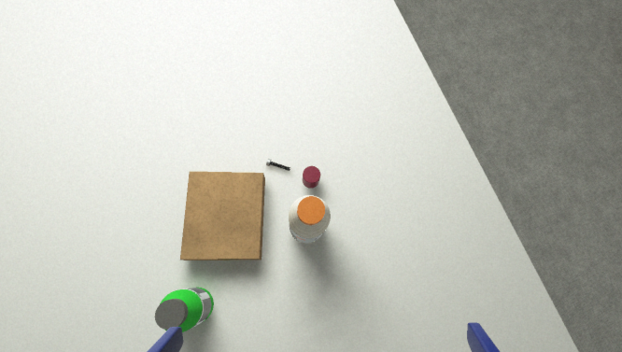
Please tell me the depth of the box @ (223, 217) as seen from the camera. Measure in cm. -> 51 centimeters
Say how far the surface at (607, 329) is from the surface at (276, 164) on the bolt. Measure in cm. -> 160.3 centimeters
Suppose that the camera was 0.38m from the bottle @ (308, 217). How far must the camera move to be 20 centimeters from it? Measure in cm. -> 18 centimeters
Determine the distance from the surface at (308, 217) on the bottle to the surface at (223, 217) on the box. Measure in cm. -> 15.1 centimeters
